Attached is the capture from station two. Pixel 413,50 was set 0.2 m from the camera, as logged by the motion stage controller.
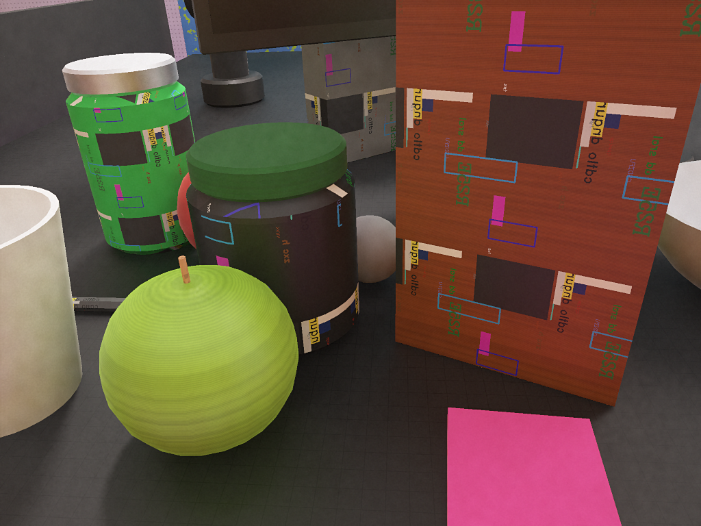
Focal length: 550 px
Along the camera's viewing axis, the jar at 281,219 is 0.221 m out.
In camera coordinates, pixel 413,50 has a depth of 0.2 m.
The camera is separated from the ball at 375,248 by 0.296 m.
